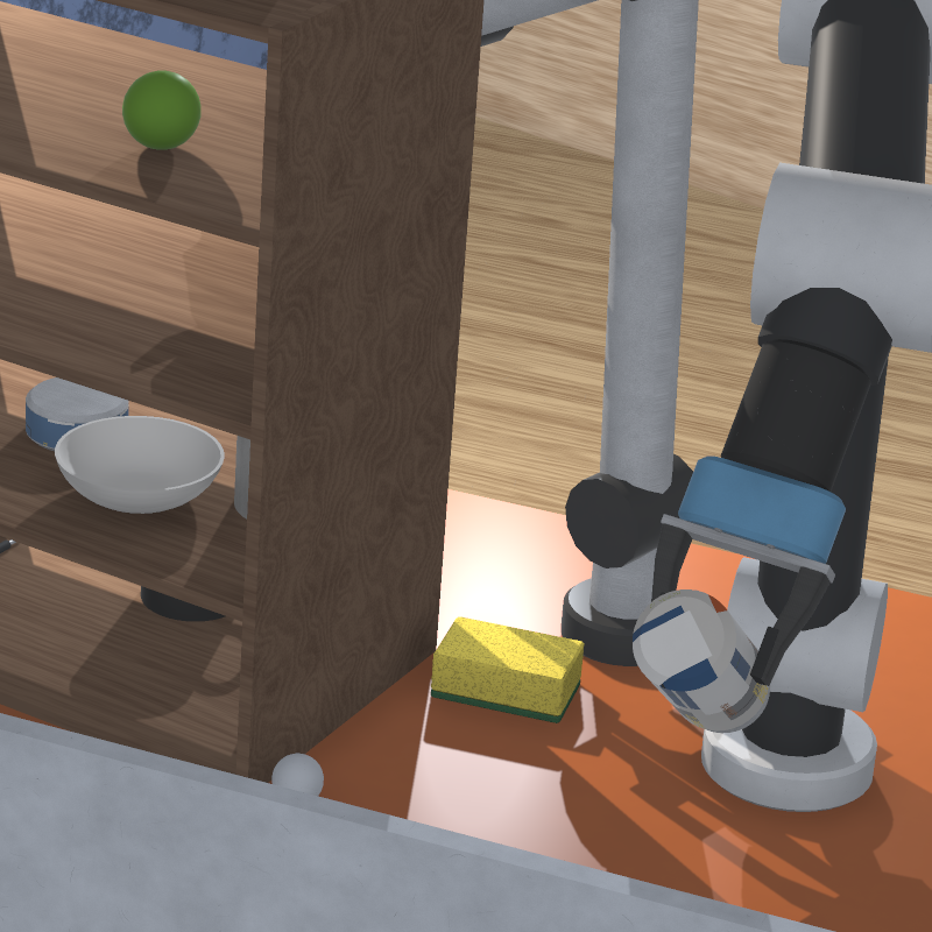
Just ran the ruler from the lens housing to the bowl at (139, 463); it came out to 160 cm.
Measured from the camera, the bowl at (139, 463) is 160 cm away.
